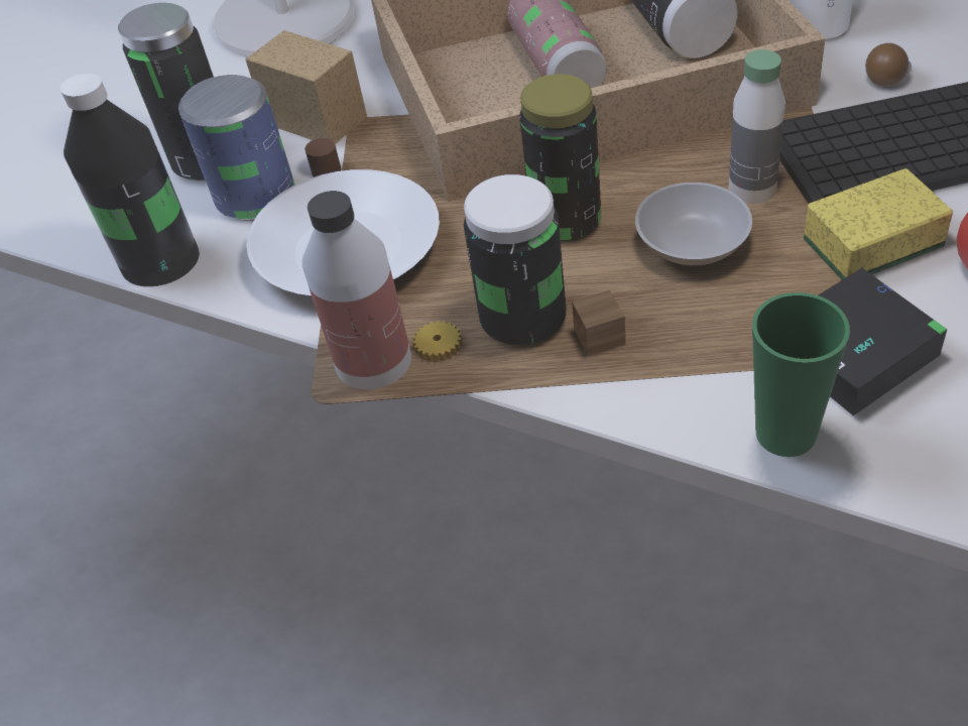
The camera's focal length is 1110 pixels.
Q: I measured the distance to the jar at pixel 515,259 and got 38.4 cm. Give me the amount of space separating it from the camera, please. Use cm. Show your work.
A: Distance ≈ 38.4 cm, as given
No estimate is needed, so the answer is 38.4 cm.
